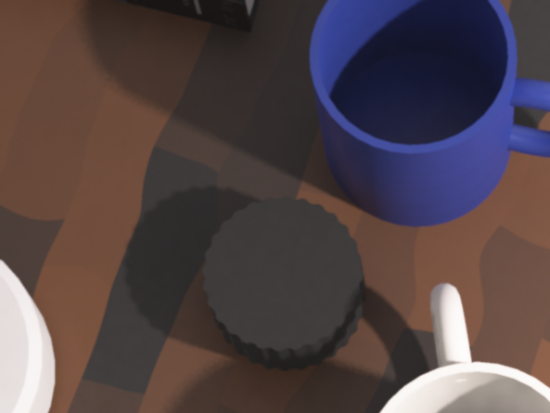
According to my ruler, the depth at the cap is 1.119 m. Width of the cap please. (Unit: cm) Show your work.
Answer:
Depth ≈ 111.9 cm (as stated)
Opposite edges: (208, 306), (361, 261)
Apparent span = √((361 - 208)² + (306 - 261)²) = 159 px
Focal length ≈ 2390 px
Real span = depth · apparent span / focal length = 111.9 · 159 / 2390 = 7.4 cm
